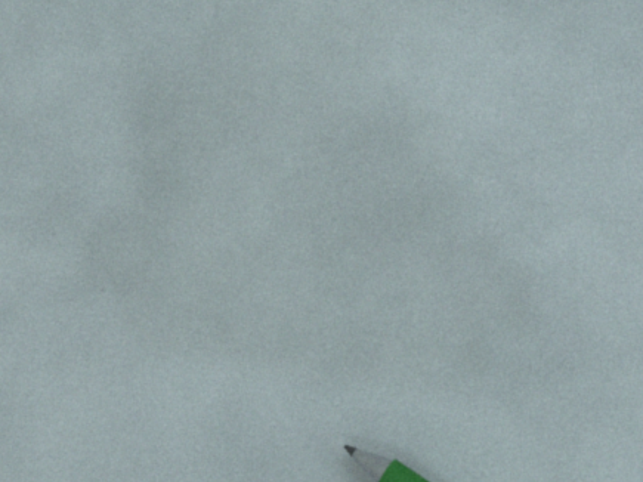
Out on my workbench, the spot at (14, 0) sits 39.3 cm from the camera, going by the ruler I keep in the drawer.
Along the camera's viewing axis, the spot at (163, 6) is 37.6 cm out.
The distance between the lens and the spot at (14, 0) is 39.3 cm.
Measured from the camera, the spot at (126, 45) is 37.5 cm away.
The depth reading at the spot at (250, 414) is 32.8 cm.
